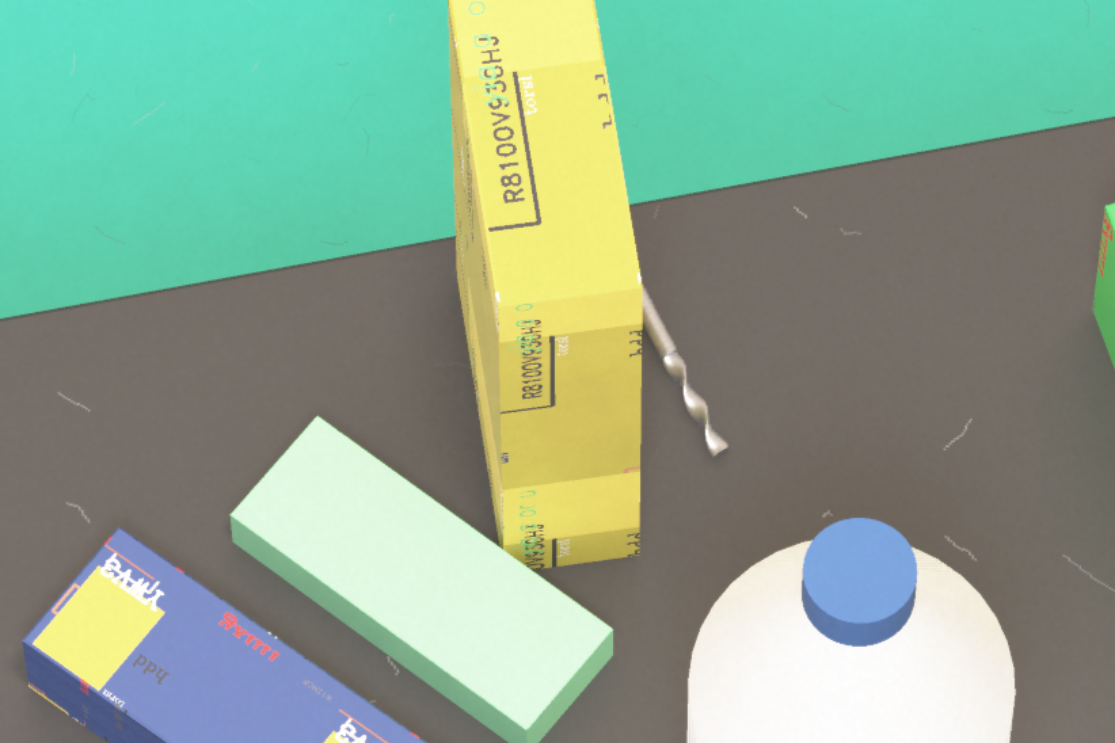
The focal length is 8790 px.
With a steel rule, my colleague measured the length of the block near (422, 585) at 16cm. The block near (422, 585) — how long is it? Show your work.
Actual size ≈ 16.0 cm (your figure)
So the length is 16.0 cm.
